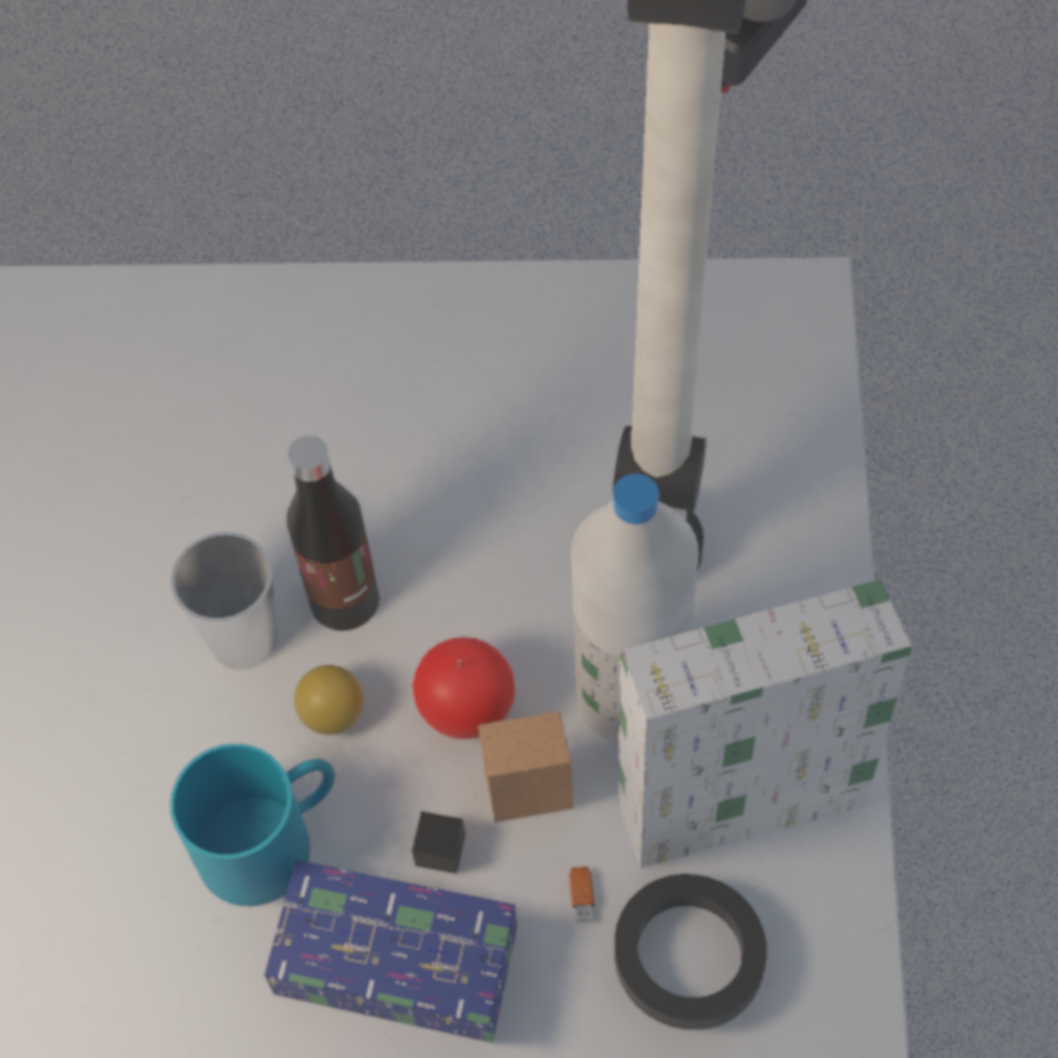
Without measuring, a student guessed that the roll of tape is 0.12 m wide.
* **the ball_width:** 0.05 m
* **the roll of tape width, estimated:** 0.11 m
